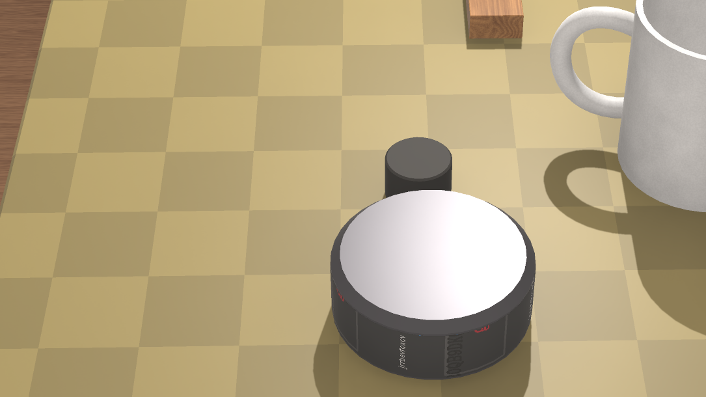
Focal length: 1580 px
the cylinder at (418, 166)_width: 3 cm
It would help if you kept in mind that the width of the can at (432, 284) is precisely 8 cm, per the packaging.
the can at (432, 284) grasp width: 8 cm
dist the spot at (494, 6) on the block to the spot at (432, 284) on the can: 22 cm
